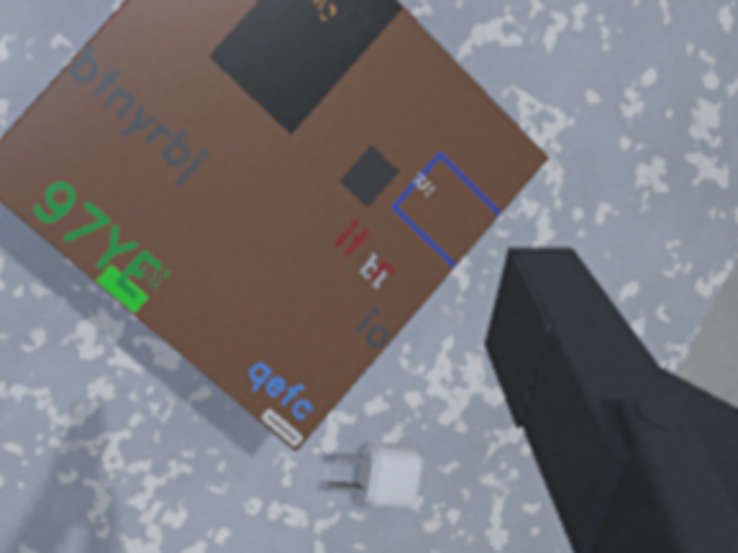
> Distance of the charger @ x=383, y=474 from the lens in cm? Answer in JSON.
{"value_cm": 38.7}
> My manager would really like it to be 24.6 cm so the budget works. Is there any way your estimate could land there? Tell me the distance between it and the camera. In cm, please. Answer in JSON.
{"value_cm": 38.7}
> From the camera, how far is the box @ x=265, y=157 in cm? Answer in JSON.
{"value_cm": 31.6}
